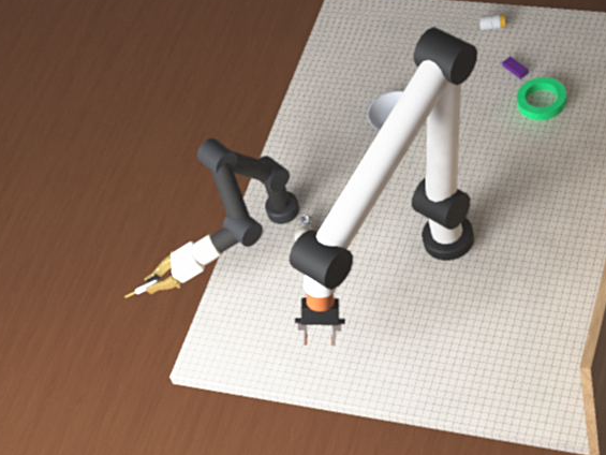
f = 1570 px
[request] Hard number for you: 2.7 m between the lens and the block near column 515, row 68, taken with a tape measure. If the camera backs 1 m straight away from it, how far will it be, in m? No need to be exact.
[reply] 3.7
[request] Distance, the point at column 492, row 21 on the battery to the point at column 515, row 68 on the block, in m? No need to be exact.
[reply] 0.1
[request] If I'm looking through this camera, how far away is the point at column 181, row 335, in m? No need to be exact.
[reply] 3.2
